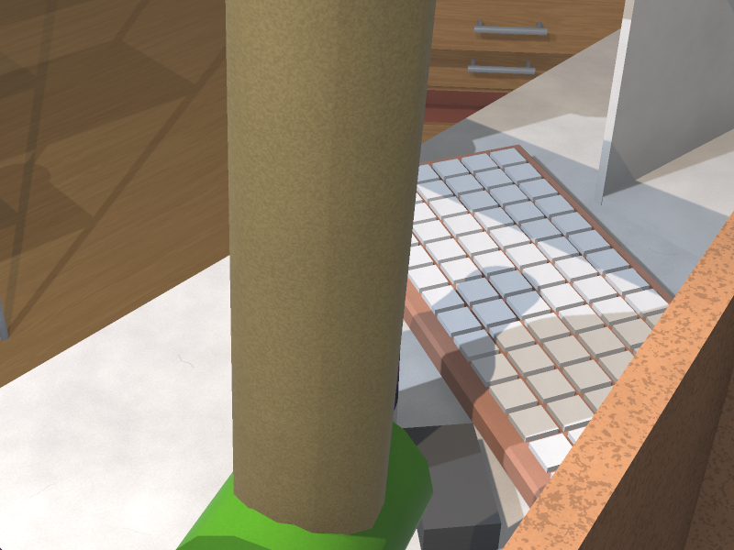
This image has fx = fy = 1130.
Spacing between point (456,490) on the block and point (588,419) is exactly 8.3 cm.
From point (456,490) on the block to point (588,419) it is 8.3 cm.
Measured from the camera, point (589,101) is 87.5 cm away.
